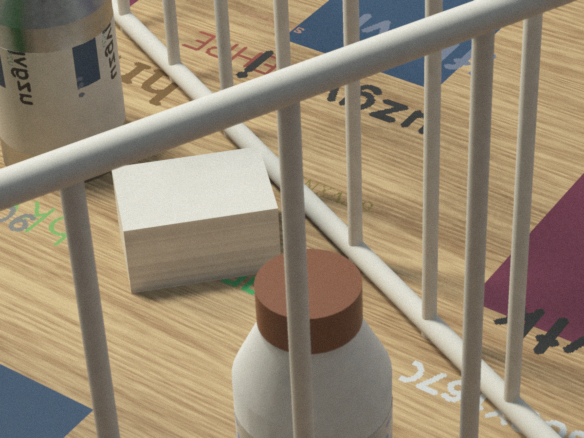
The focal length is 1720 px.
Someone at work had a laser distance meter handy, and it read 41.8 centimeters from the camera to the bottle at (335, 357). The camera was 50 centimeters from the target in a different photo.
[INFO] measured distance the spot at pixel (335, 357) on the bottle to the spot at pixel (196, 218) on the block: 14.3 centimeters.
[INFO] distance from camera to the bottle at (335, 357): 41.8 centimeters.
